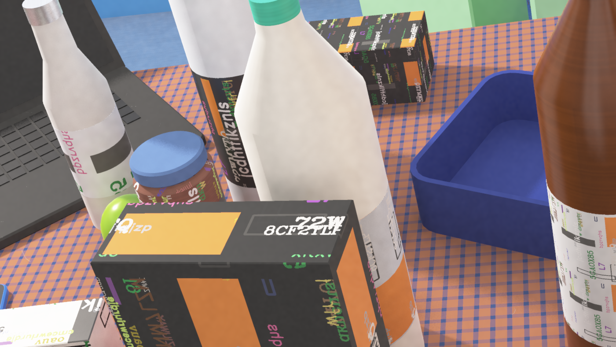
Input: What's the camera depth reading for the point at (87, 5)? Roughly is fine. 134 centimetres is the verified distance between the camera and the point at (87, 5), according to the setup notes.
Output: 134 centimetres
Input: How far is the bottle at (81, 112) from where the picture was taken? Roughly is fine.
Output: 102 centimetres
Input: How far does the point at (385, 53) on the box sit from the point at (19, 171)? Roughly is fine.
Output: 40 centimetres
